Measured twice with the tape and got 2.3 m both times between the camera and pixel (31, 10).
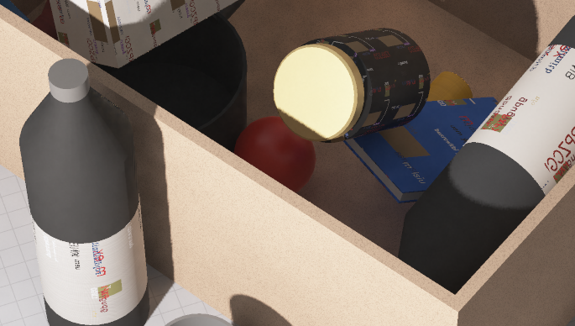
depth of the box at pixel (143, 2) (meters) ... 2.1
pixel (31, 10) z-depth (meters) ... 2.3
